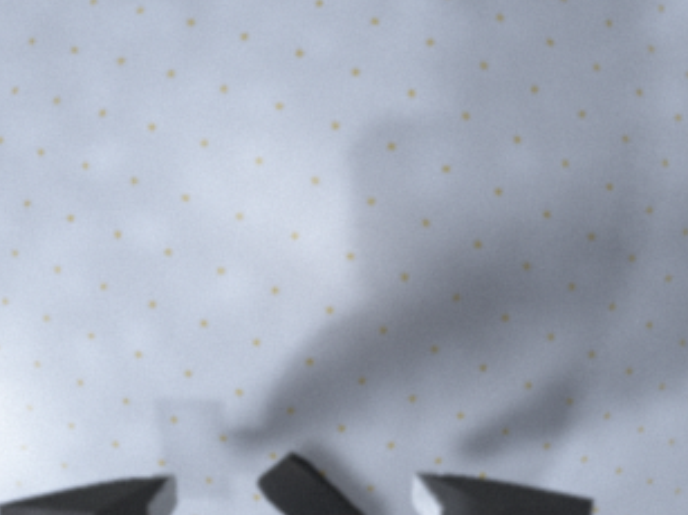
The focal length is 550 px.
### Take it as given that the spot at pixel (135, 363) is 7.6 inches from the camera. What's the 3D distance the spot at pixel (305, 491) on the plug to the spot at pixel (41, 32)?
I get 8.1 inches.

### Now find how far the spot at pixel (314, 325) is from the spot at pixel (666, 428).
6.4 inches

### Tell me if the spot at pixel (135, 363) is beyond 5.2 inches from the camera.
yes

